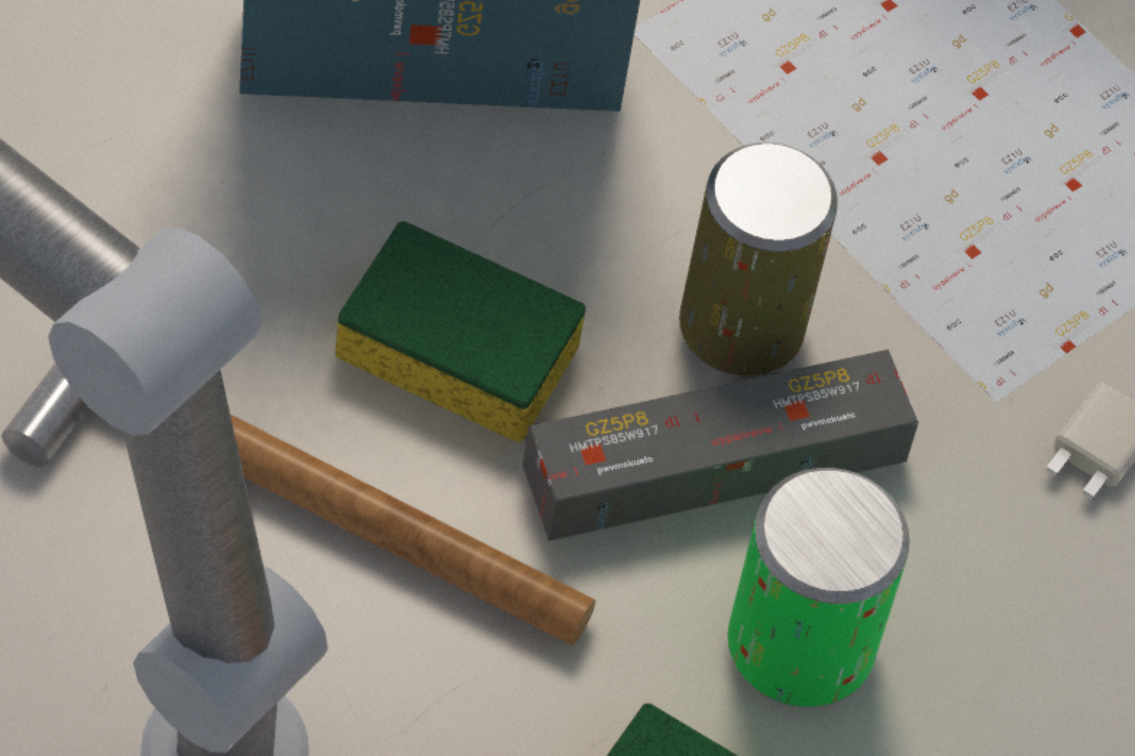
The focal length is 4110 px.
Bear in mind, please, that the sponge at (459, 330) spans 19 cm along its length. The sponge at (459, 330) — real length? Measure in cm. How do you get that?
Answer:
Physical size ~ 19.0 cm (your figure)
So the length is 19.0 cm.
